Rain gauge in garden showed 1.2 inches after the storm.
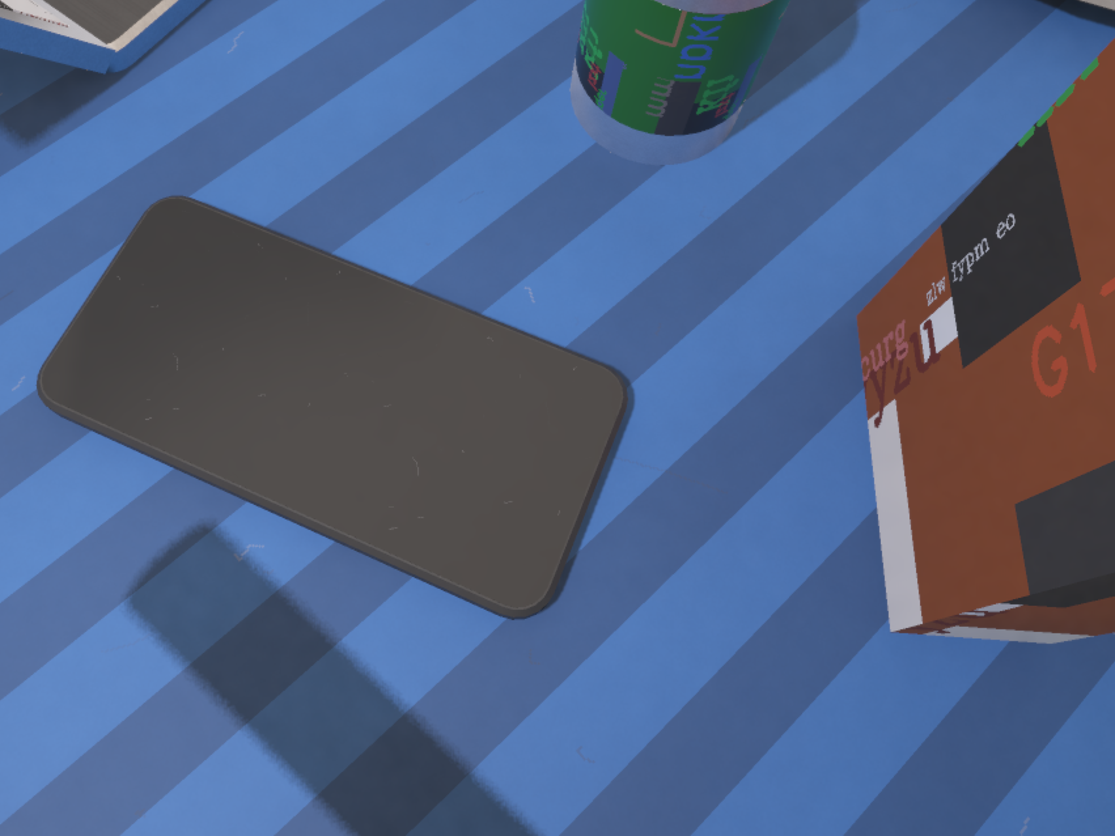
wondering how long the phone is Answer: Approximately 5.6 inches
